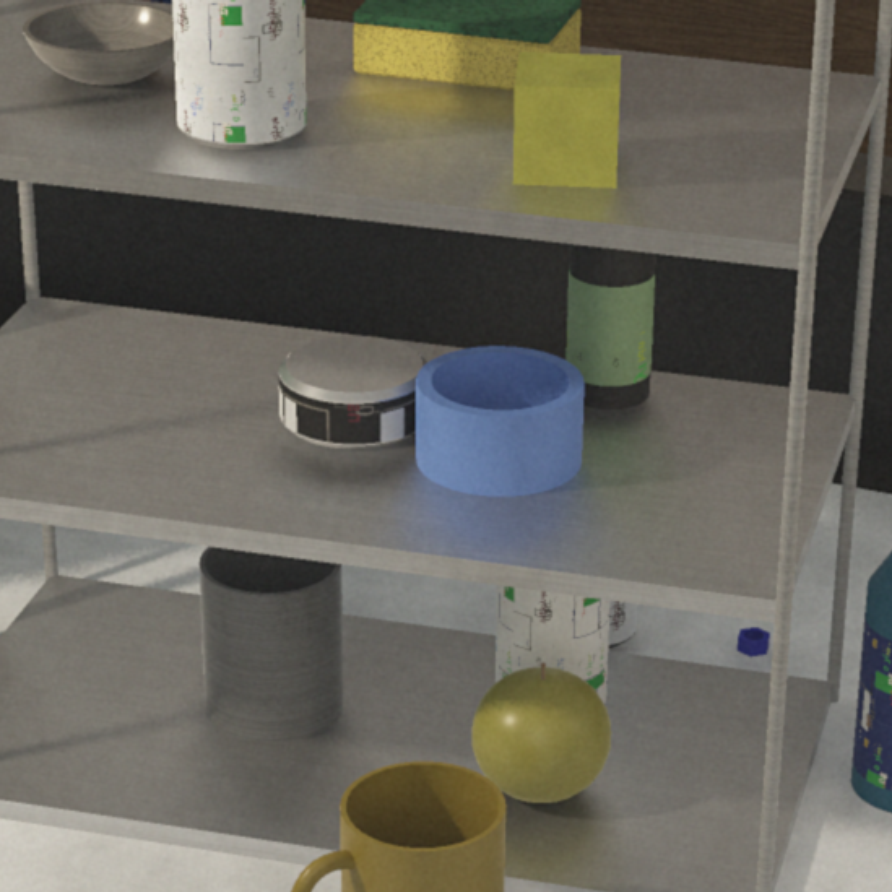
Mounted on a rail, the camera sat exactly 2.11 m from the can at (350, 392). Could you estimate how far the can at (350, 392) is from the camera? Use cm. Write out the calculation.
Distance ~ 211.0 cm, as given
So the depth is 211.0 cm.
